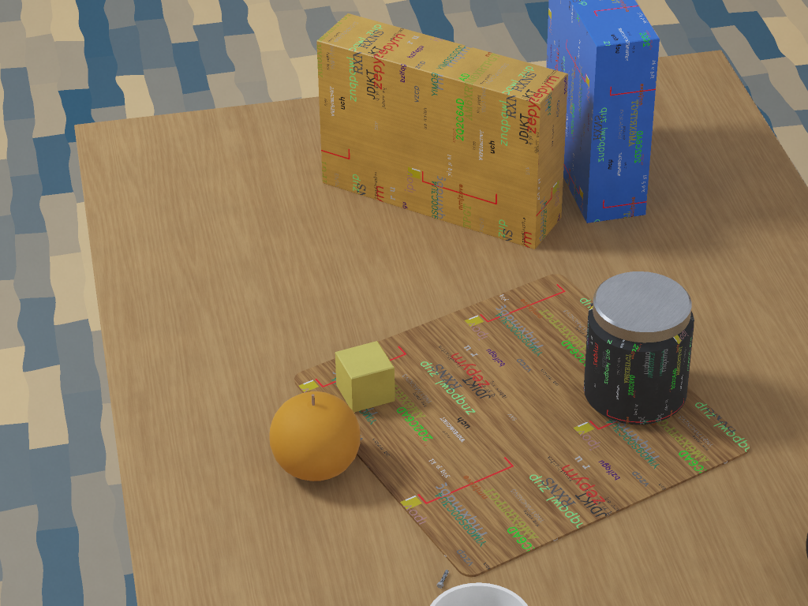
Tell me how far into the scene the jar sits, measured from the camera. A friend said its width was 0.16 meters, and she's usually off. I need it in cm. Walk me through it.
Actual span ≈ 8.7 cm
Opposite edges: (586, 344), (690, 352)
Apparent span = √((690 - 586)² + (352 - 344)²) = 104 px
Focal length ≈ 2010 px
Distance from the camera = focal length × actual span / apparent span = 2010 × 8.7 / 104 = 168.1 cm
